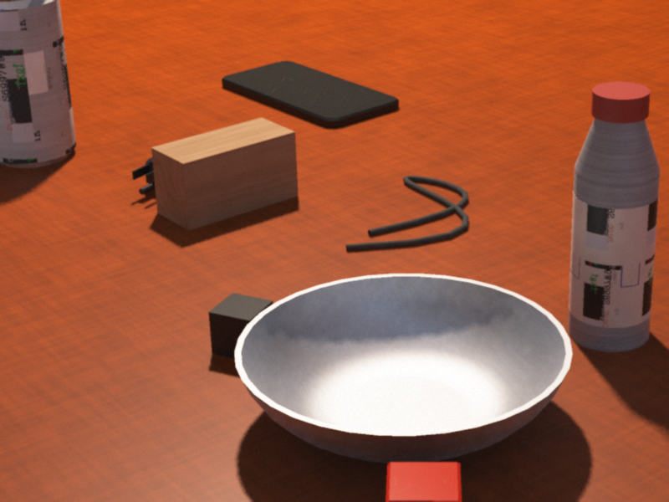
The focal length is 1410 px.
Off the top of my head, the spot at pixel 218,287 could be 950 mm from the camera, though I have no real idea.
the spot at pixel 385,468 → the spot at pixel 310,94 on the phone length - 560 mm
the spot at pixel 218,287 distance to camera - 877 mm
